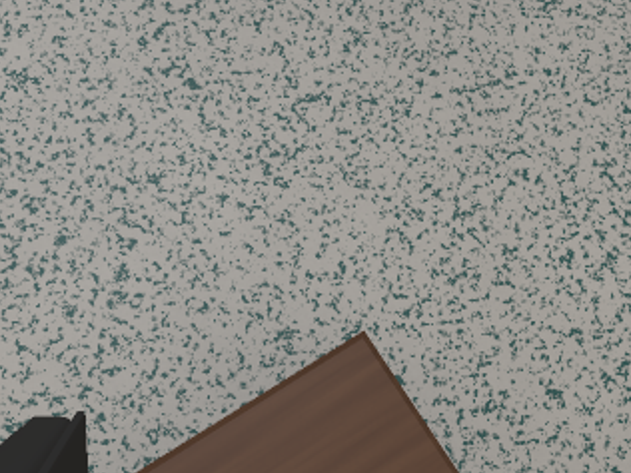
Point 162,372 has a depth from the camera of 205mm.
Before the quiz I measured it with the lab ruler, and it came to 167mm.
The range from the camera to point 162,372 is 167mm.
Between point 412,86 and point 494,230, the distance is 29mm.
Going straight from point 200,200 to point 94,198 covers 16mm.
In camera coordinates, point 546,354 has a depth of 173mm.
